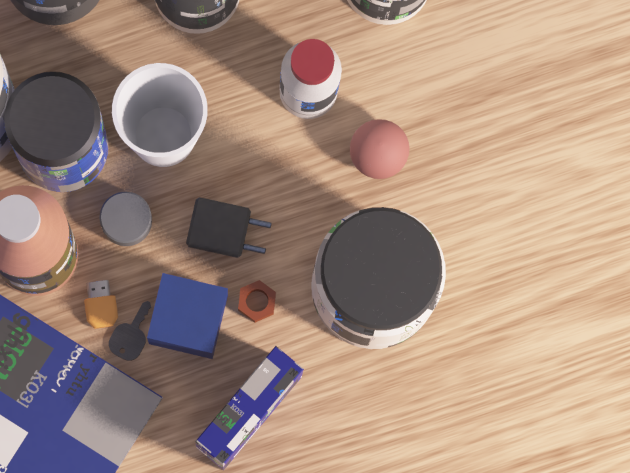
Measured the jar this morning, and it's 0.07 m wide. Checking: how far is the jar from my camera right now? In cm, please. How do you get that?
True size = 7.0 cm (from the question)
Opposite edges: (320, 246), (433, 309)
Size in the image = √((433 − 320)² + (309 − 246)²) = 129 px
Focal length ≈ 2730 px
Depth = focal length × true size / size in the image = 2730 × 7.0 / 129 = 148.1 cm
